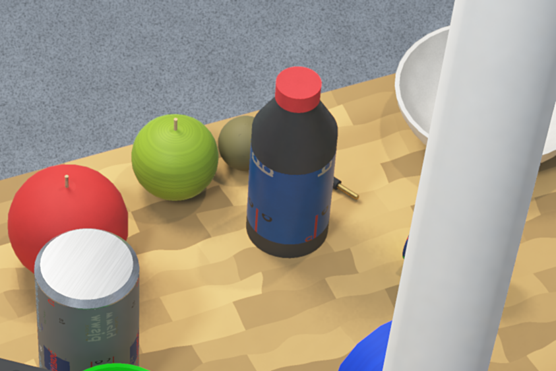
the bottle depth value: 1.47 m.
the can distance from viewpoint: 1.37 m.
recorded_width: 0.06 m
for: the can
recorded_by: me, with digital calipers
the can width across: 0.06 m.
